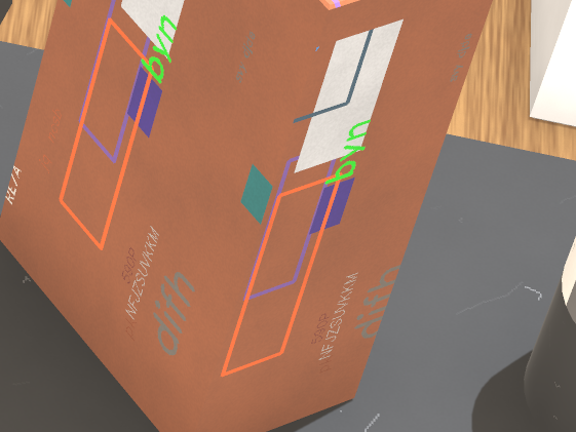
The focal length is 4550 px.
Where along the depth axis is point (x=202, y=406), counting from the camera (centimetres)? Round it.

120 centimeters

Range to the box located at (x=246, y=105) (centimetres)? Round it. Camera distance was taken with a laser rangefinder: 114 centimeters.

114 centimeters

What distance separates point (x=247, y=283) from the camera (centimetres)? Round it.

117 centimeters

